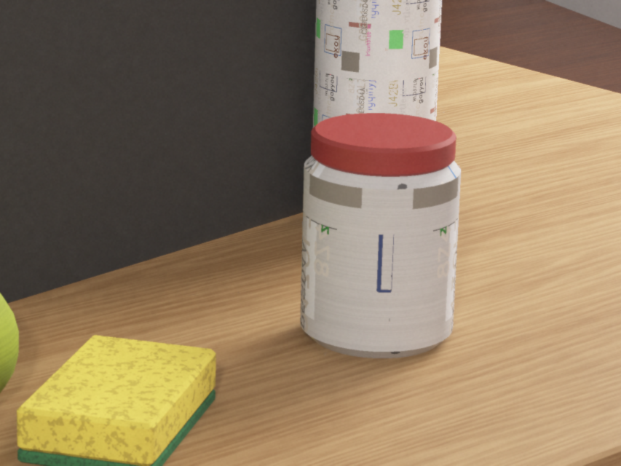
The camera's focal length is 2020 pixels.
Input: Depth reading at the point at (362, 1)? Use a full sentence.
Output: Measured from the camera, the point at (362, 1) is 119.6 cm away.
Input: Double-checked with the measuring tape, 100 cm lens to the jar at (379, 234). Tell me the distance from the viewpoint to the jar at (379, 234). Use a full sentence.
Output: In camera coordinates, the jar at (379, 234) has a depth of 100 cm.
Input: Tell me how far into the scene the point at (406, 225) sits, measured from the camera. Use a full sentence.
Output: The point at (406, 225) has a depth from the camera of 100 cm.
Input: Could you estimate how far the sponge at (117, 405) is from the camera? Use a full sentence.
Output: The sponge at (117, 405) is at a depth of 89.2 cm.
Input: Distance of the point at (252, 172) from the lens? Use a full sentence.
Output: The distance between the lens and the point at (252, 172) is 121.6 cm.
